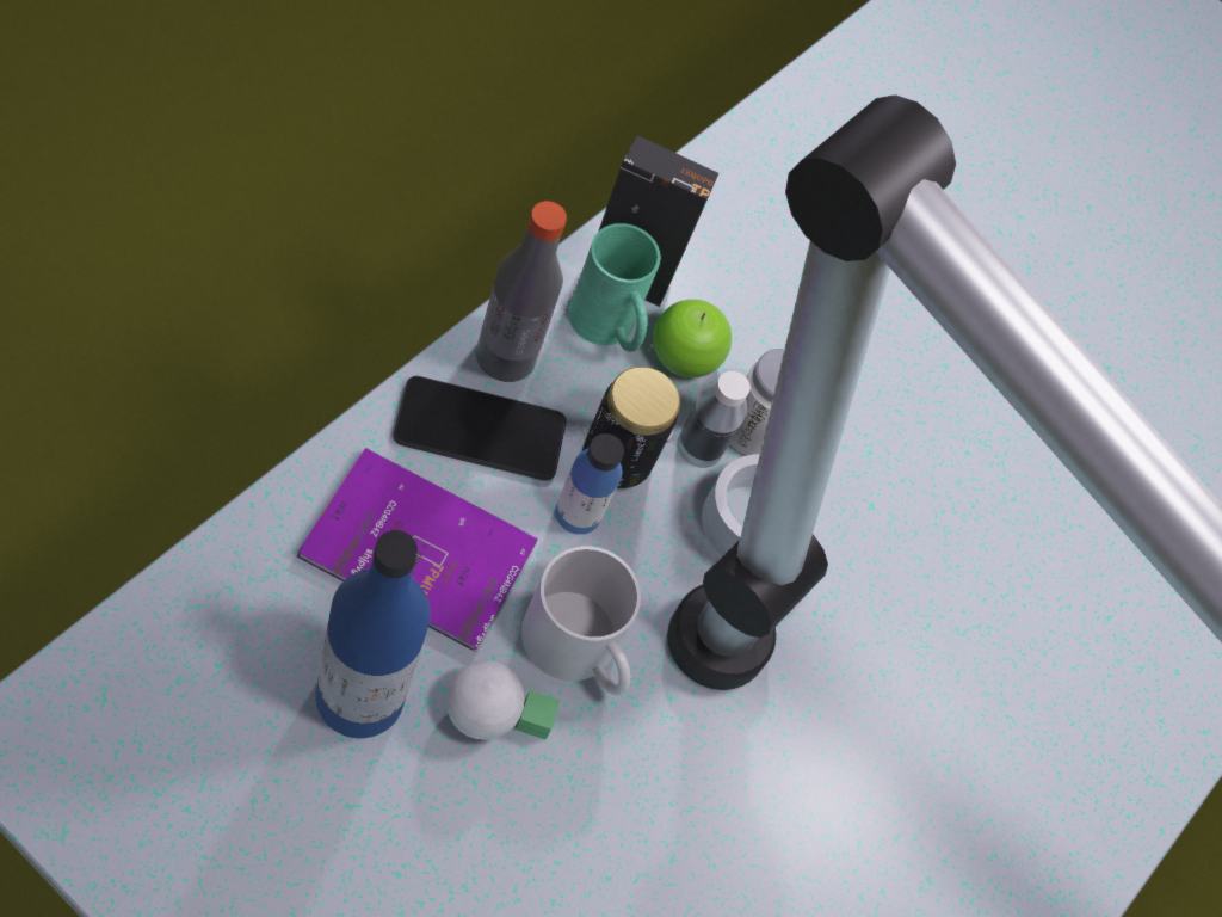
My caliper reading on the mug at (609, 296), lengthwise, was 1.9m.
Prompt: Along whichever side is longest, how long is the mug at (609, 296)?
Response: 1.9m can't be right. It looks like about 0.12m.

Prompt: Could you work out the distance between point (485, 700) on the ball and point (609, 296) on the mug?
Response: 0.42m or so.

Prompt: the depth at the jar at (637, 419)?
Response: Looks like 1.49m.

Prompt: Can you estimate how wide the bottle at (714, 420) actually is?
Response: That'd be about 0.05m.

